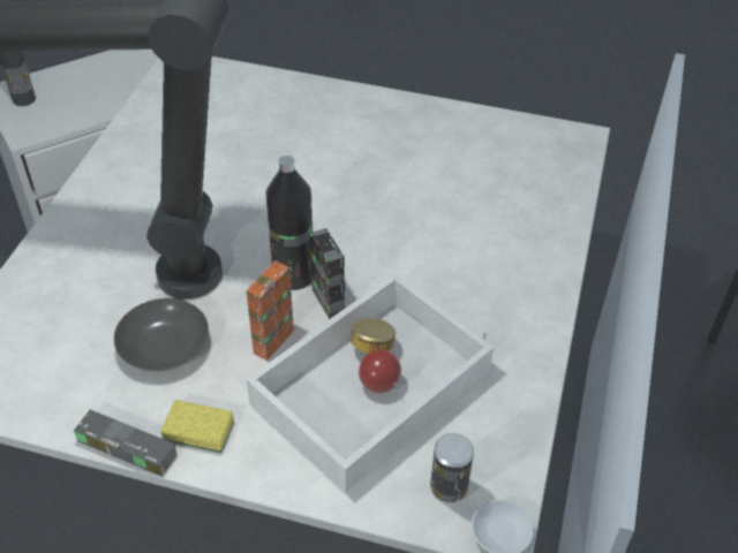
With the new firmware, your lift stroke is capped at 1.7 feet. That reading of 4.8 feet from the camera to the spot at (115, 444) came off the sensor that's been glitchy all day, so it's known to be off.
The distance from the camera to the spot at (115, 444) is 5.6 feet.
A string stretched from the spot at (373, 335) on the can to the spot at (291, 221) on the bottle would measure 0.9 feet.
